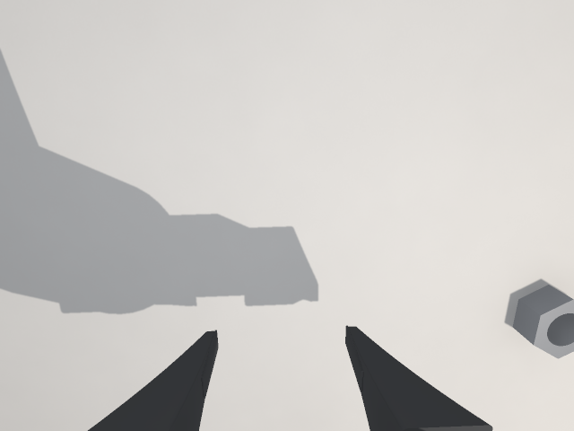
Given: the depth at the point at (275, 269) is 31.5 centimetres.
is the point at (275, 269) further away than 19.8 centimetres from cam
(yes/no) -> Yes.
